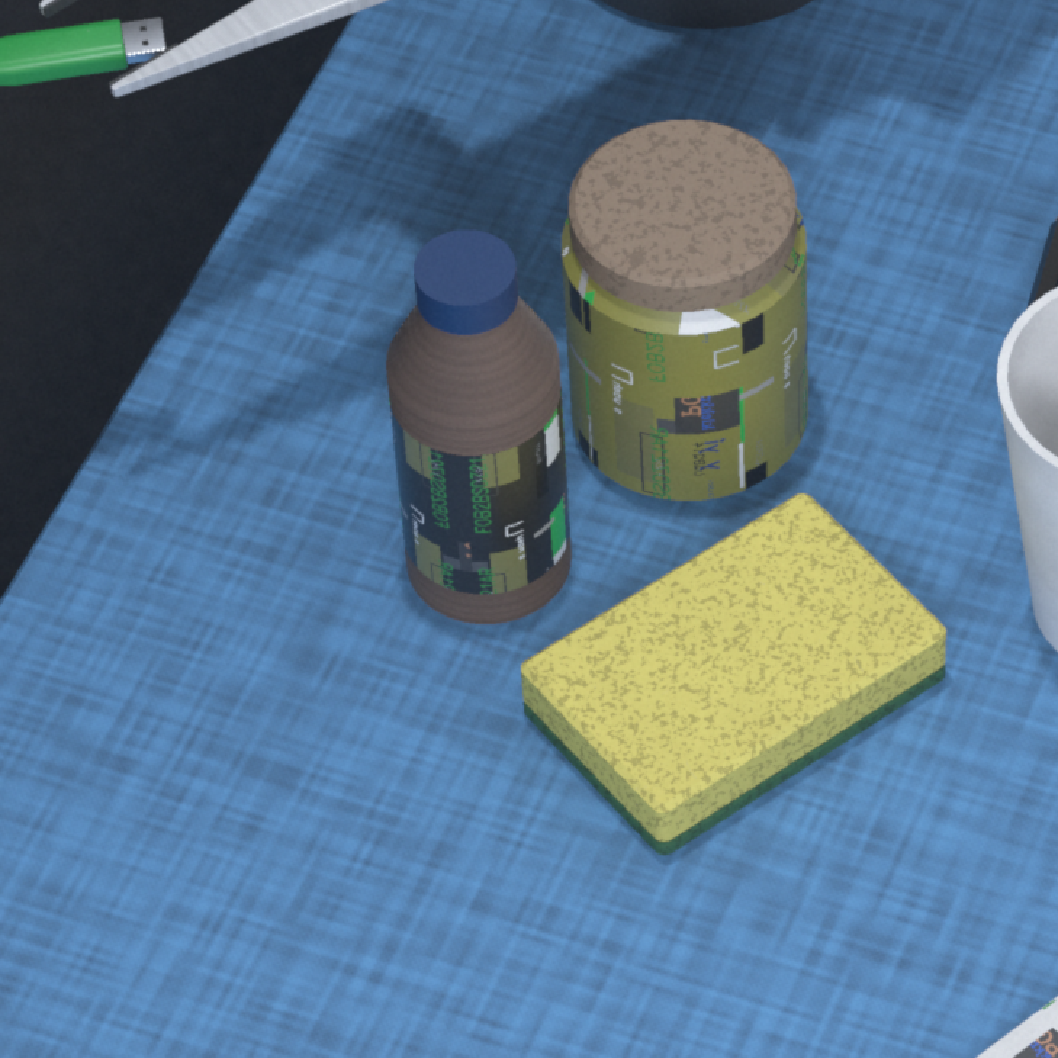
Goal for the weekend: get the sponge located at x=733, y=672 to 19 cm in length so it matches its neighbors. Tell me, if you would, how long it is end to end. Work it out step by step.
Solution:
Depth ≈ 164.7 cm
Endpoints: (577, 770), (888, 571)
Size in the image = √((888 − 577)² + (770 − 571)²) = 369 px
Focal length ≈ 5440 px
Physical size = depth × size in the image / focal length = 164.7 × 369 / 5440 = 11.2 cm
